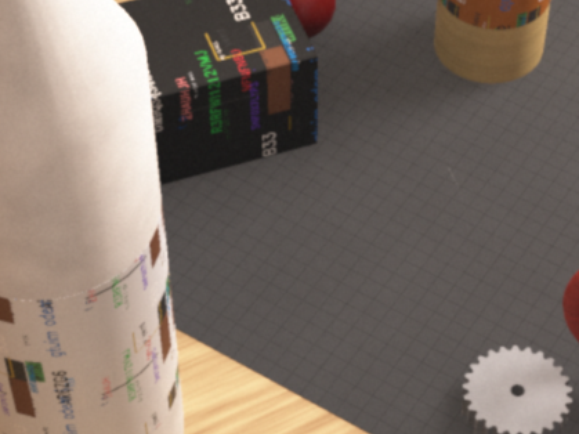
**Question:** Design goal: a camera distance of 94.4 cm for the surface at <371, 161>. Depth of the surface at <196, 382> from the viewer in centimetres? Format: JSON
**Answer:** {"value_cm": 77.4}

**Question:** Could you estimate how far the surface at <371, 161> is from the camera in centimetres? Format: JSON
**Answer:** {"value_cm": 86}

